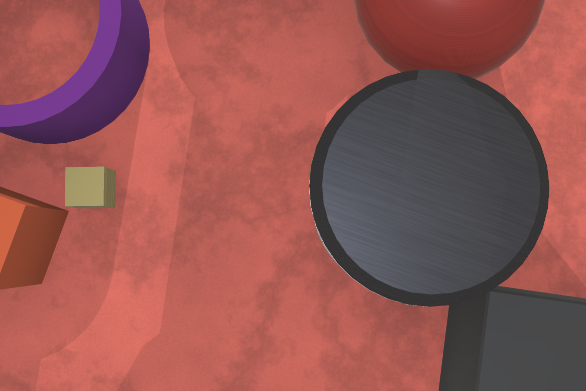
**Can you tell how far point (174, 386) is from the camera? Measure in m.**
0.319 m from the camera.

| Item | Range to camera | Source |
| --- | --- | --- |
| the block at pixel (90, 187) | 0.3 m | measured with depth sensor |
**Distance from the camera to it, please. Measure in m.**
The depth is 0.3 m.

